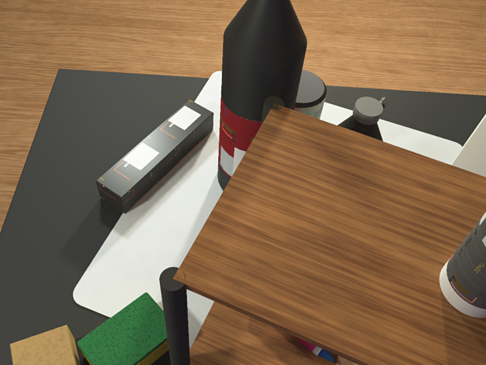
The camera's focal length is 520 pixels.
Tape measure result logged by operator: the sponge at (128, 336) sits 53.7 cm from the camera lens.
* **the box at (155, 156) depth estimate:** 68.5 cm
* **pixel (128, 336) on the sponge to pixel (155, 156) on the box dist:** 24.4 cm
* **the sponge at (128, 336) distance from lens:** 53.7 cm
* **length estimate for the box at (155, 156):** 19.4 cm
